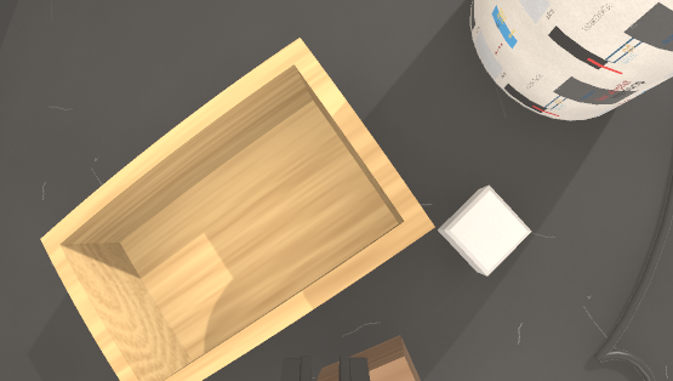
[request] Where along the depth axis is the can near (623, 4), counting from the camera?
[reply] In camera coordinates, the can near (623, 4) has a depth of 89 millimeters.
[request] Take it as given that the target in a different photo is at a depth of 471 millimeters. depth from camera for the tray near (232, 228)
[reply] The camera is separated from the tray near (232, 228) by 183 millimeters.
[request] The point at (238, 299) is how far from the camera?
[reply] The range from the camera to the point at (238, 299) is 181 millimeters.
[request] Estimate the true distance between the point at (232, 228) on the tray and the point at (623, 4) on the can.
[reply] Going straight from the point at (232, 228) on the tray to the point at (623, 4) on the can covers 148 millimeters.
